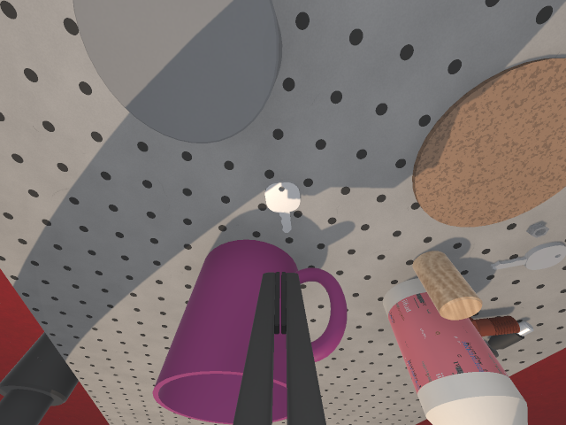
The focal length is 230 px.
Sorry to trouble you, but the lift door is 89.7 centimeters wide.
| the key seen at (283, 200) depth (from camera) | 16 centimeters |
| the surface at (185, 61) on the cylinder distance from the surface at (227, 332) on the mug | 12.3 centimeters |
